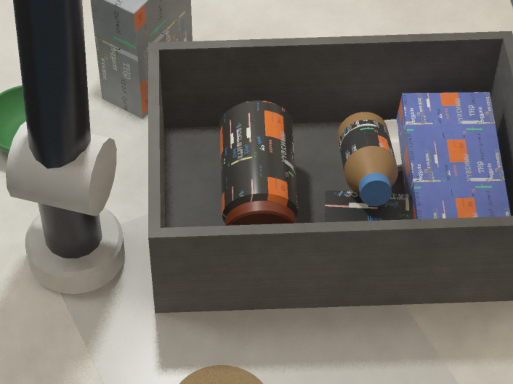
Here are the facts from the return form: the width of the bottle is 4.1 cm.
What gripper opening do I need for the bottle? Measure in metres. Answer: The physical width of the bottle comes out to 0.041 m.
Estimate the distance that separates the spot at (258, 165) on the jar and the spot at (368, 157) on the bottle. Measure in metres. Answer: Taking depth into account, the spot at (258, 165) on the jar and the spot at (368, 157) on the bottle are 0.088 m apart.
